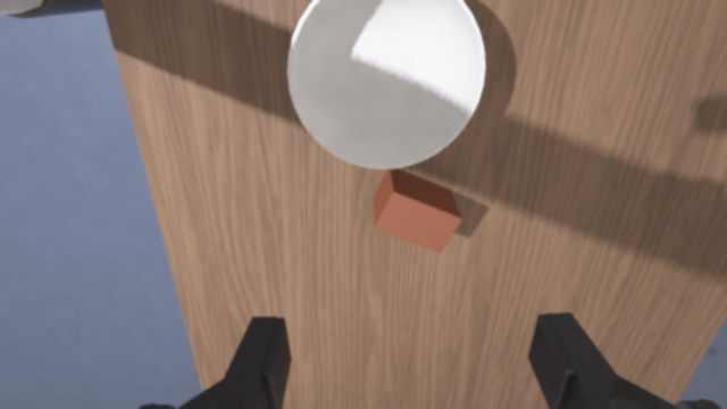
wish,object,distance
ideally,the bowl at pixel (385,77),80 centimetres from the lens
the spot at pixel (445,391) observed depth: 68.1 centimetres
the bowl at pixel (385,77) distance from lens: 43.6 centimetres
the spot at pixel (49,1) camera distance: 38.7 centimetres
